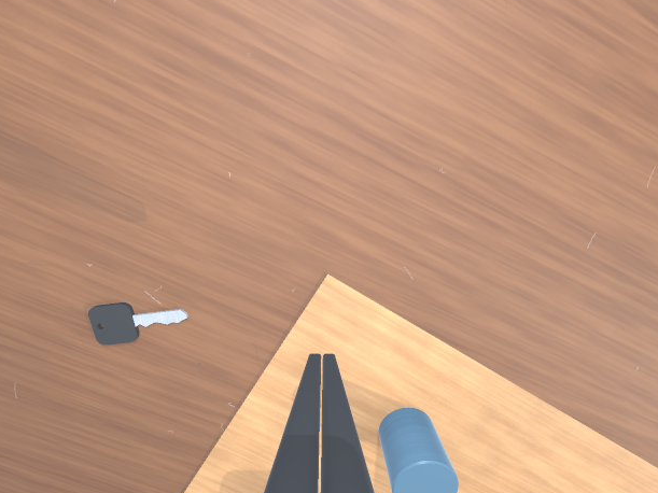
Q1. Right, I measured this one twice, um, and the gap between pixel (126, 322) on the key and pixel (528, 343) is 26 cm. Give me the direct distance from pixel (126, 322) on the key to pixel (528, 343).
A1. 26 cm

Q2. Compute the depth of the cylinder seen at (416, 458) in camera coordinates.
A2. ~17.5 cm

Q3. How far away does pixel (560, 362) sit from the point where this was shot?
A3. ~20.9 cm

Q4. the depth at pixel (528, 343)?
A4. ~20.5 cm

